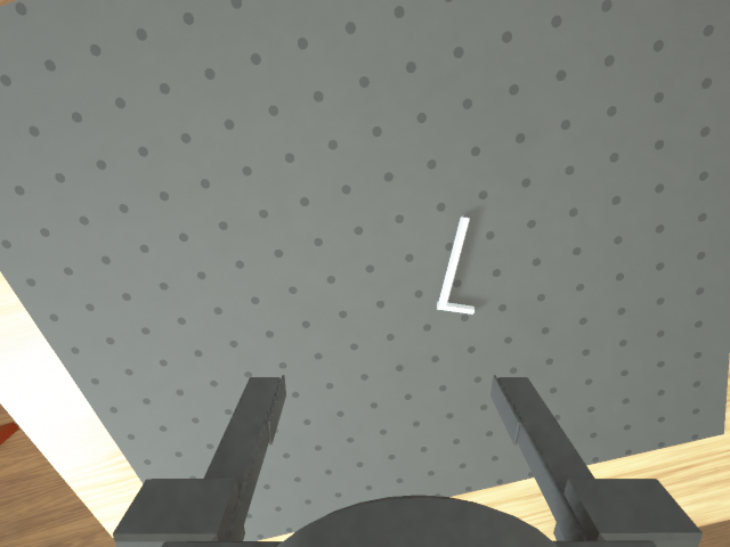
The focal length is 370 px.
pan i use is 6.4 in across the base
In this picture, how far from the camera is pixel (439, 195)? 9.1 in
